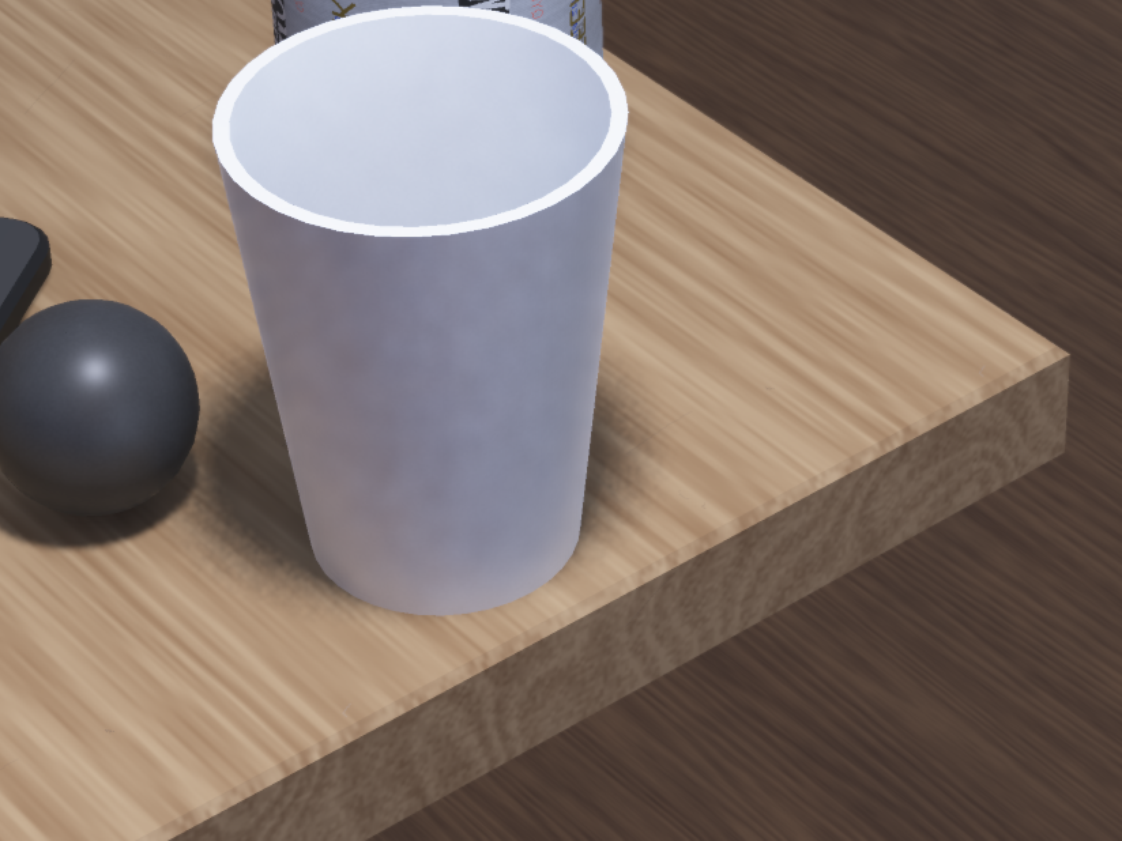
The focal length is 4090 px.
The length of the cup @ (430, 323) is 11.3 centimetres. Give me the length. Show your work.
True span = 11.3 cm (given)
There's nothing to calculate: the length is 11.3 cm.
